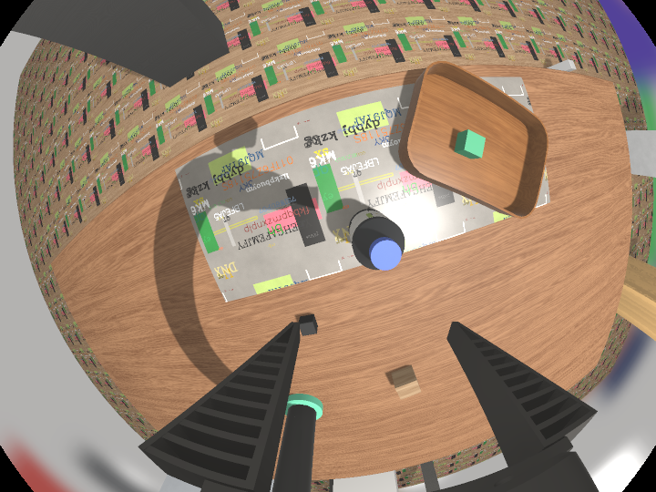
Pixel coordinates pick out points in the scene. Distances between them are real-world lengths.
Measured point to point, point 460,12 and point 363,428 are 2143mm apart.
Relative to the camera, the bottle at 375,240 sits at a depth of 230mm.
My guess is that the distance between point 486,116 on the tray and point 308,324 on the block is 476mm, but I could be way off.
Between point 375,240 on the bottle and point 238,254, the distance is 232mm.
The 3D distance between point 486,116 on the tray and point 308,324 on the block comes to 446mm.
